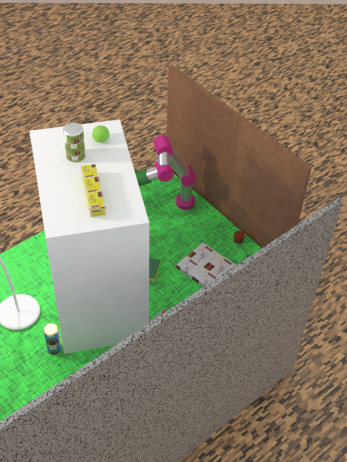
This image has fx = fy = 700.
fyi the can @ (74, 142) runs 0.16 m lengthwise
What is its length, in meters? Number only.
0.16
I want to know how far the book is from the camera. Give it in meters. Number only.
3.49
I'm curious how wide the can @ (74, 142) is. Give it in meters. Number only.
0.08
